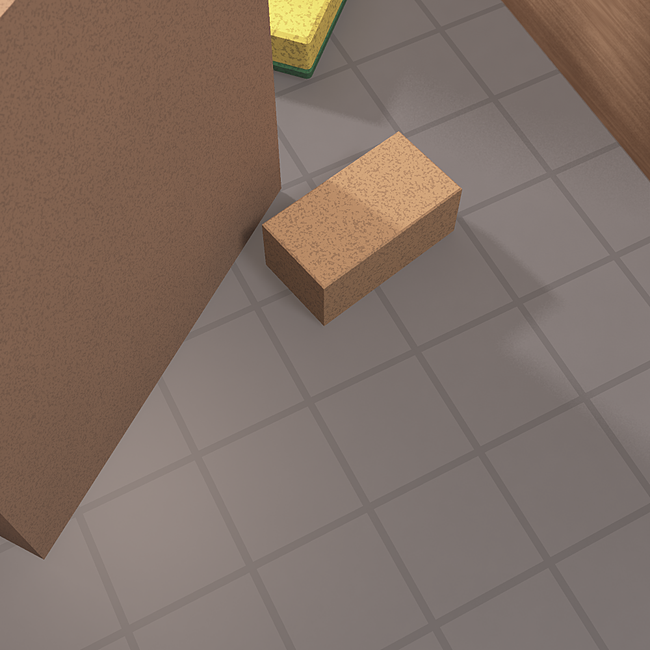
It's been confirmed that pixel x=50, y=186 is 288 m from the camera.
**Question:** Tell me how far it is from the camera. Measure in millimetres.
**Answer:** About 288 mm, going by the photo. Is 288 m a typo?

